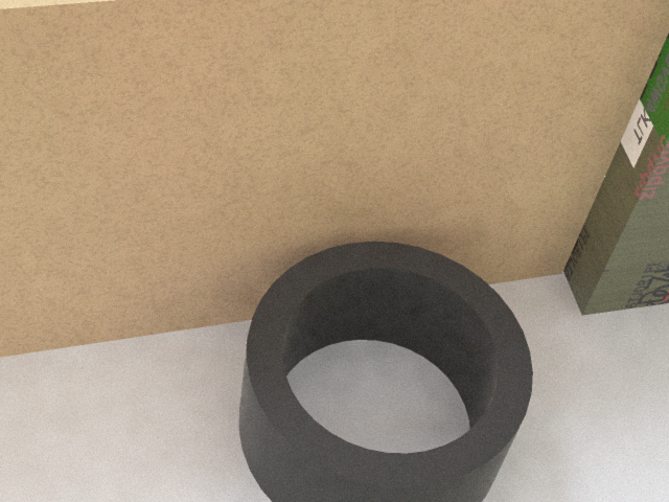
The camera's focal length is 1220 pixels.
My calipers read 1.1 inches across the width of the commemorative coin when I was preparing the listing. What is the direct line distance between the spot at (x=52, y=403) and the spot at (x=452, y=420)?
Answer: roughly 5.9 inches
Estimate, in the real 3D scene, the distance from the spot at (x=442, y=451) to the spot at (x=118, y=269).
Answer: roughly 5.2 inches
